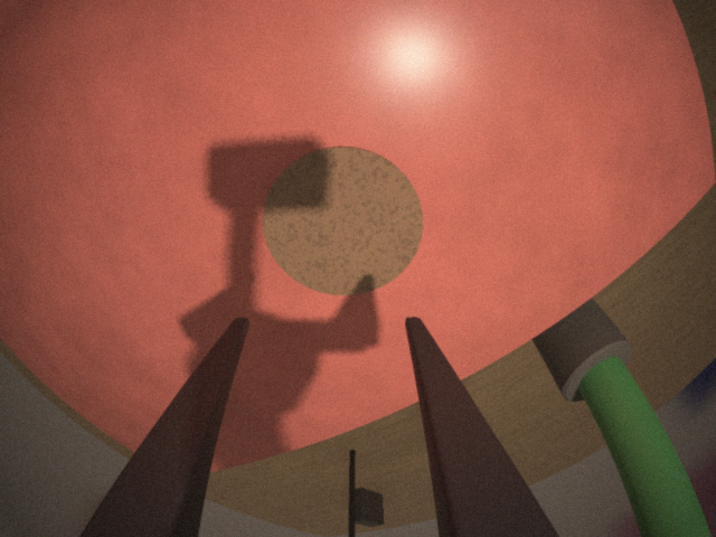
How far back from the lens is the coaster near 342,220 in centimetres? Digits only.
16.9
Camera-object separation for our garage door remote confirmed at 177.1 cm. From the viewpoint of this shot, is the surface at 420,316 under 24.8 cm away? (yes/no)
yes
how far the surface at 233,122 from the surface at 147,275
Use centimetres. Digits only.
13.2
